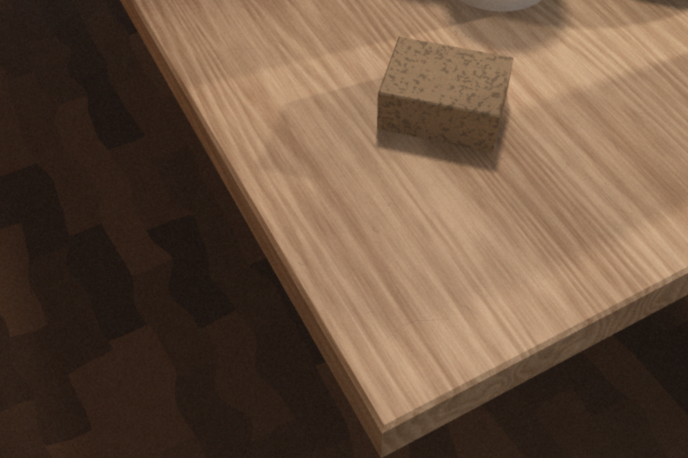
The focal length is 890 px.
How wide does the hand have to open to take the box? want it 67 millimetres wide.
For the box, the width is 62 millimetres.
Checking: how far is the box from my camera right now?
Relative to the camera, the box sits at a depth of 448 millimetres.
